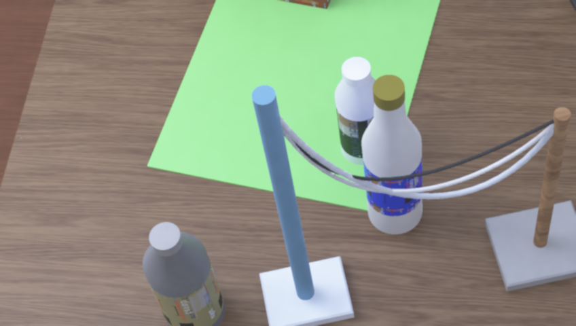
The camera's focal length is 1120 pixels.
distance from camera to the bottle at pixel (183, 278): 42.6 in
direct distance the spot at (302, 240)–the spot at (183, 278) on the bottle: 4.8 in
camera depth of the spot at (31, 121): 53.6 in
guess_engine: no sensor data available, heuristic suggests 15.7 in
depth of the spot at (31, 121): 53.6 in
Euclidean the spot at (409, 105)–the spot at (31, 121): 18 in
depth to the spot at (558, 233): 46.8 in
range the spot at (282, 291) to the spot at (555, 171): 12.5 in
